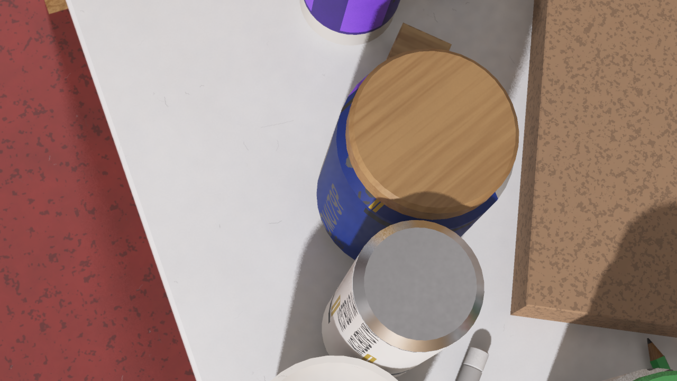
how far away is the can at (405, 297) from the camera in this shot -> 0.439 meters.
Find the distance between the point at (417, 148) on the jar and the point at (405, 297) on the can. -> 0.068 meters.
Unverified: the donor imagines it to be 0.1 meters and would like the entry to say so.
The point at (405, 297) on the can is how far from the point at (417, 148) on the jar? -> 0.068 meters.
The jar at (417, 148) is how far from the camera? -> 0.471 meters.
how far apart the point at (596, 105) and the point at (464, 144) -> 0.137 meters.
